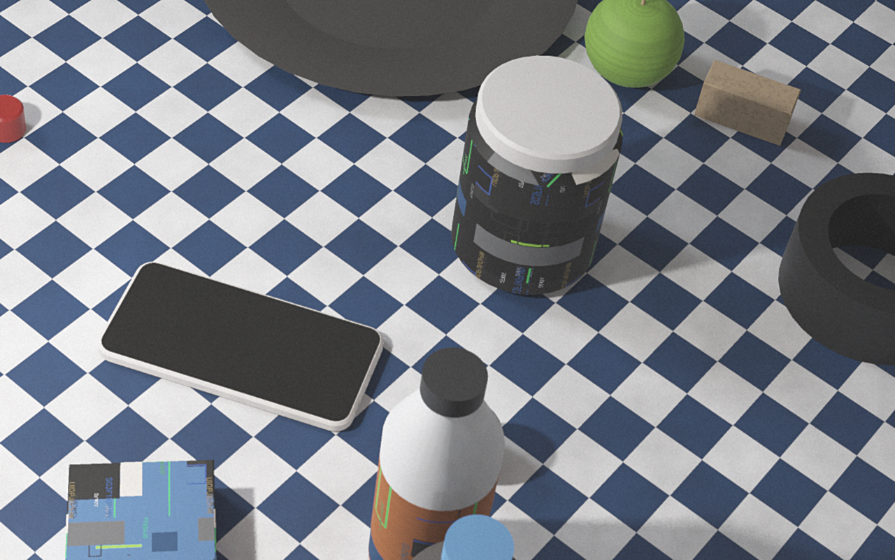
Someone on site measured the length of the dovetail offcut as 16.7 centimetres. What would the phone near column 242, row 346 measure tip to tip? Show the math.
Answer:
Distance ≈ 96.8 cm
Opposite edges: (117, 305), (367, 384)
Span in pixels = √((367 − 117)² + (384 − 305)²) = 262 px
Focal length ≈ 1700 px
True span = distance × span in pixels ÷ focal length = 96.8 × 262 ÷ 1700 = 14.9 cm
